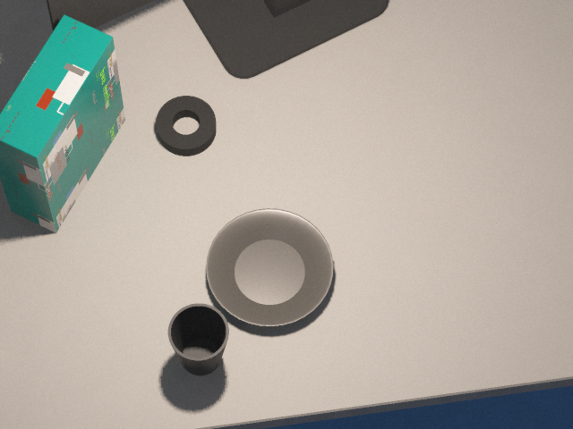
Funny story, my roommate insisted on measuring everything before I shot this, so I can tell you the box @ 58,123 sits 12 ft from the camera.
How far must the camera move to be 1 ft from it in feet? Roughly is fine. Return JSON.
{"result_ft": 11}

